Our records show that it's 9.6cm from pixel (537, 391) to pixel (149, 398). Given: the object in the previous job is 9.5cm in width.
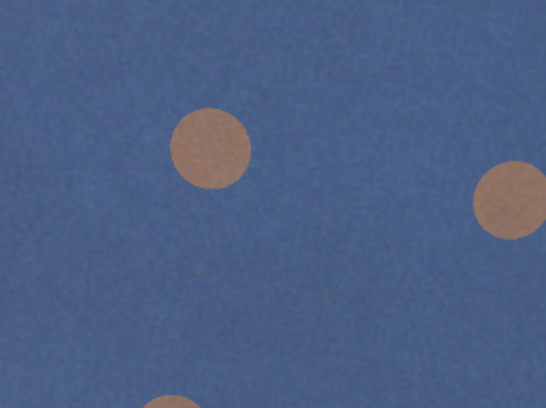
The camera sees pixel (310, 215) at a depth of 15.8cm.
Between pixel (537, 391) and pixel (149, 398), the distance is 9.6cm.
